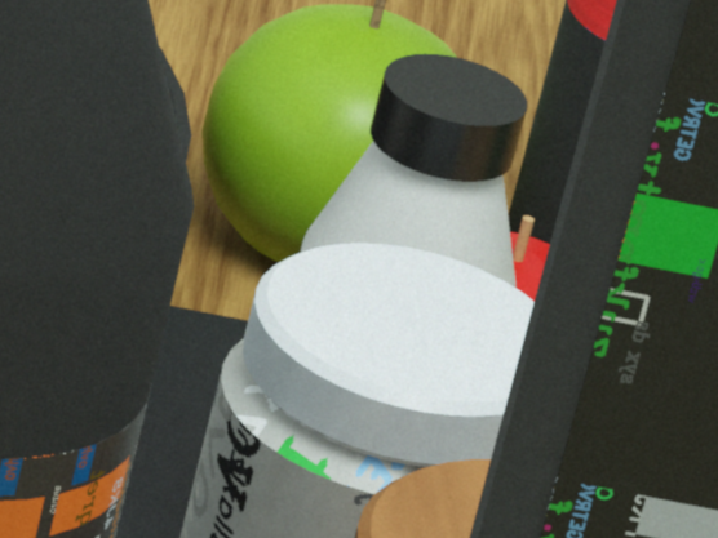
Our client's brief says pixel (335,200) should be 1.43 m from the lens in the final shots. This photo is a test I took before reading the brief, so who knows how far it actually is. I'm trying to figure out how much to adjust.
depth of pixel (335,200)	1.21 m
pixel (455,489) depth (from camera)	1.07 m
